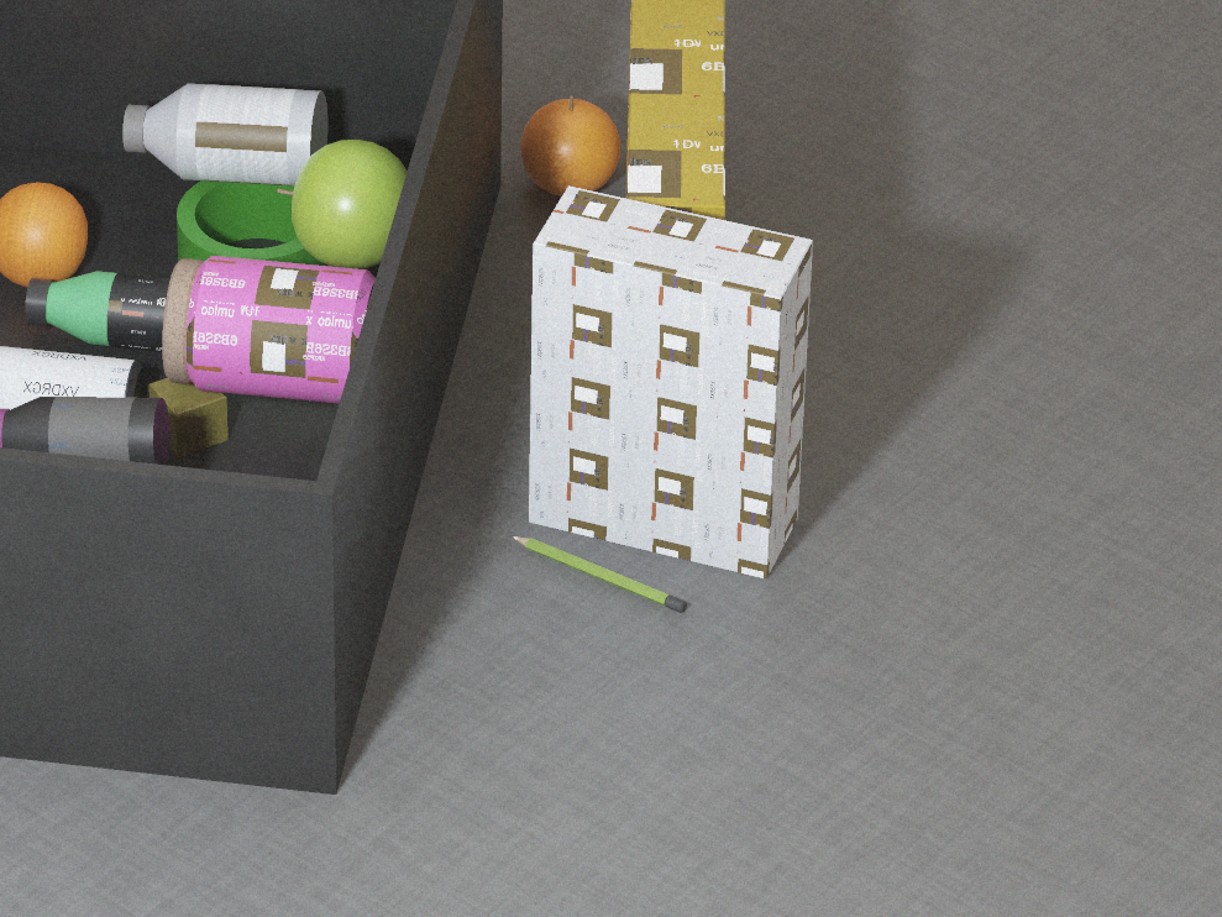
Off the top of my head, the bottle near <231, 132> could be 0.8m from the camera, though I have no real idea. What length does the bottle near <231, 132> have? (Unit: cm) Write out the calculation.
Distance from the camera ≈ 352.2 cm
Opposite edges: (122, 127), (326, 139)
Apparent size = √((326 − 122)² + (139 − 127)²) = 204 px
Focal length ≈ 5560 px
Actual size = distance from the camera × apparent size / focal length = 352.2 × 204 / 5560 = 12.9 cm
